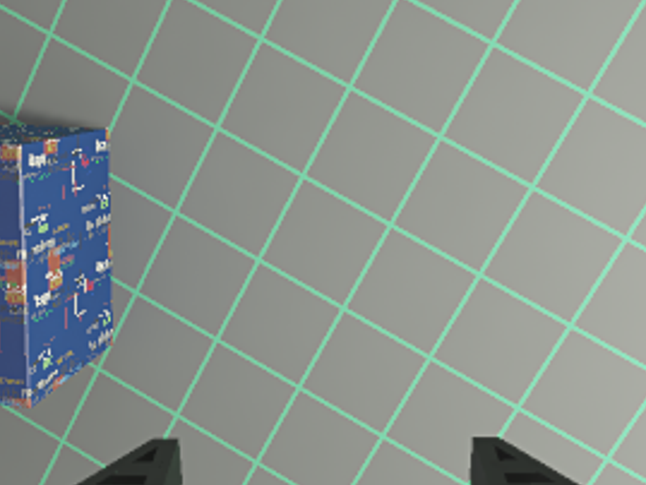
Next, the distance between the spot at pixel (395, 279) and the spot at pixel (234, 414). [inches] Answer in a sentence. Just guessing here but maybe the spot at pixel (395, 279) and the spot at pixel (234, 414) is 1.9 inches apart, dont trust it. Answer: The 3D distance between the spot at pixel (395, 279) and the spot at pixel (234, 414) comes to 3.8 inches.
